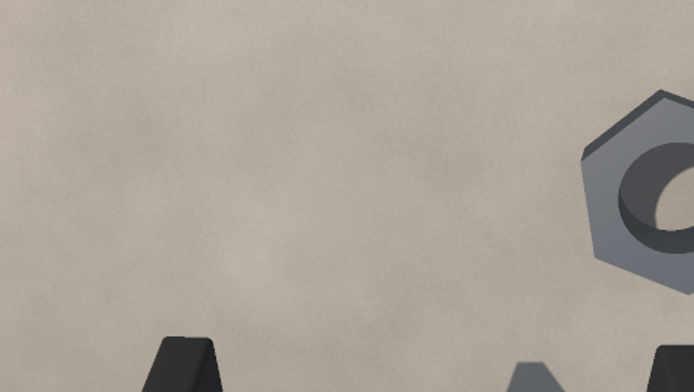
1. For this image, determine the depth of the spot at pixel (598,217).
176 millimeters
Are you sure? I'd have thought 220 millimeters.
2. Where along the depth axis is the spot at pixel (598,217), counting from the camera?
176 millimeters
